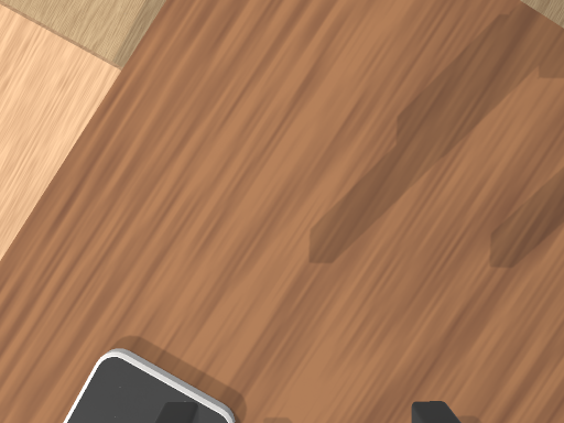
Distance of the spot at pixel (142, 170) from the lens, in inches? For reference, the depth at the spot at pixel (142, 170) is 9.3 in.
The distance between the lens and the spot at pixel (142, 170) is 9.3 in.
